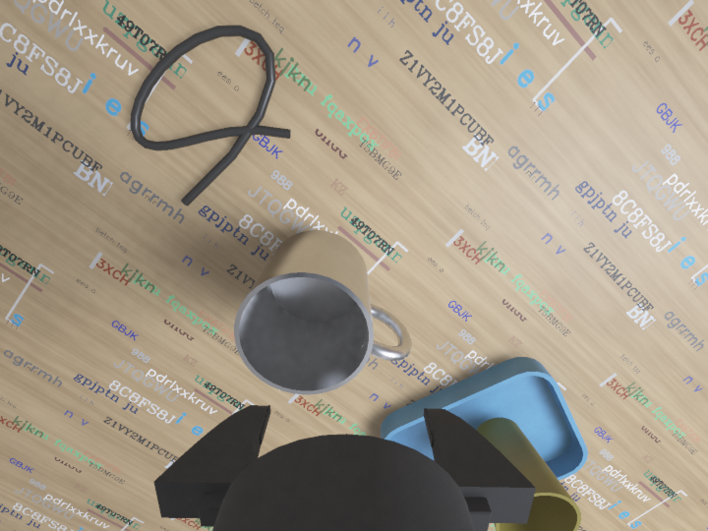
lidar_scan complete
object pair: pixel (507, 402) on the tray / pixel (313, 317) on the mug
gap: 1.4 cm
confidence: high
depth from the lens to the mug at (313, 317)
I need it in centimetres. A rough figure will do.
Approximately 33 cm.
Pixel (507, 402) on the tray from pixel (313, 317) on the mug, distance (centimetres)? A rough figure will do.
Roughly 21 cm. The 1.4 cm figure must have the wrong number or unit.
